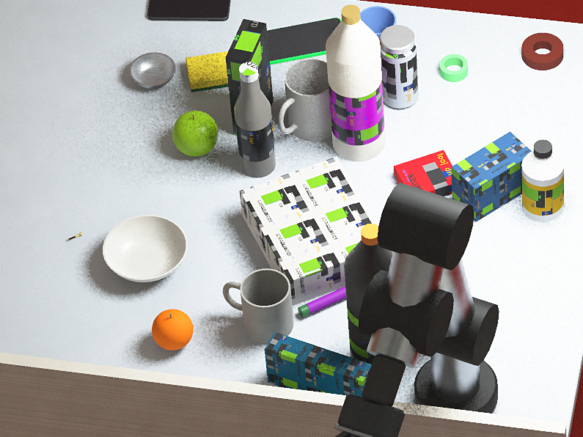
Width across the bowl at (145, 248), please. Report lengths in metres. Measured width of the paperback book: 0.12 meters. 0.14
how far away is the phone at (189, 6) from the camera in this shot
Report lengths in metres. 5.63
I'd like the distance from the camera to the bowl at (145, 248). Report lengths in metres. 5.26
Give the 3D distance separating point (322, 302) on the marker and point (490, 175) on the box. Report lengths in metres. 0.35
